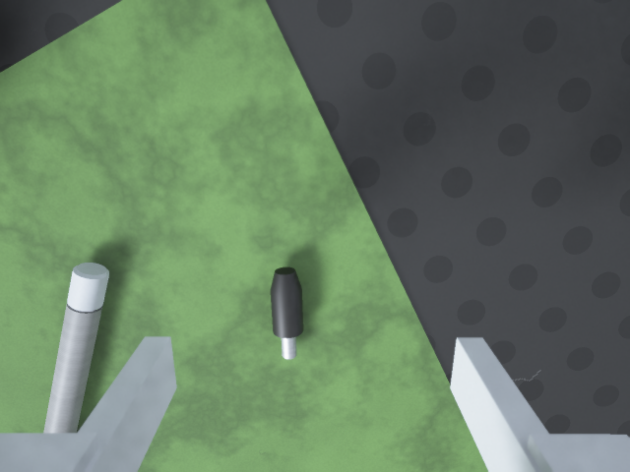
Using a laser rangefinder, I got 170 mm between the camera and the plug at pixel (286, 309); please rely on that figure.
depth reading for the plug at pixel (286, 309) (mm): 170
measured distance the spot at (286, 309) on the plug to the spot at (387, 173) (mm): 68
